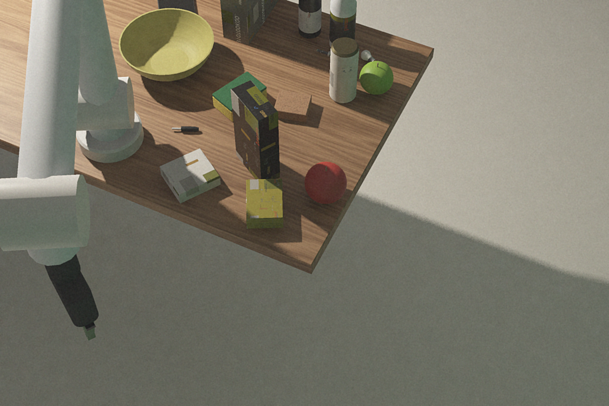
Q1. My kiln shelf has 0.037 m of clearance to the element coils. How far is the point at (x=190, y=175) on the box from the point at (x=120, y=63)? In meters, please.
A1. Looks like 0.35 m.

